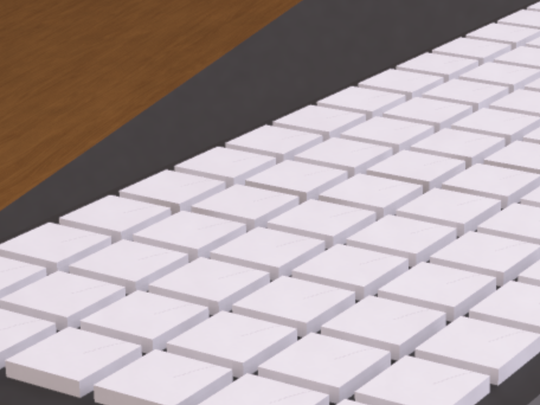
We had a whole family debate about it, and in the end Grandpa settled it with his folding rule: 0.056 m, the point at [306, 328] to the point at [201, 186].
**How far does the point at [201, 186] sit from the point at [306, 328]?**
0.056 m.

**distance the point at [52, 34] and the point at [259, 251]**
2.353 m.

